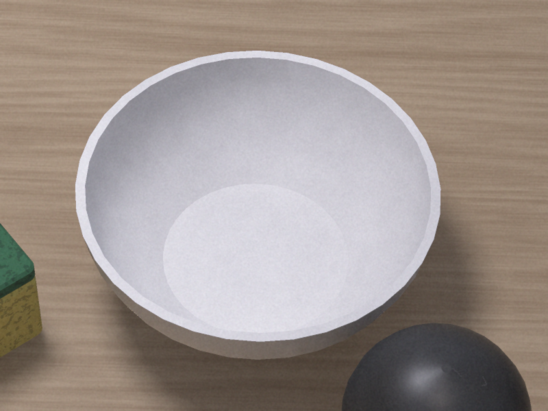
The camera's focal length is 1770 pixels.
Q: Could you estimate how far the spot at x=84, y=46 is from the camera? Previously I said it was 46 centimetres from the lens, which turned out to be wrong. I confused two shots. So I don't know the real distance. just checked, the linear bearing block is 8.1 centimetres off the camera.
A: I'd say 63.6 centimetres.
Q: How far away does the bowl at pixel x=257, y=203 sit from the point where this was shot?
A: That's 59.1 centimetres.
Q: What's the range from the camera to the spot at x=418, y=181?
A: It's roughly 56.1 centimetres from the lens.
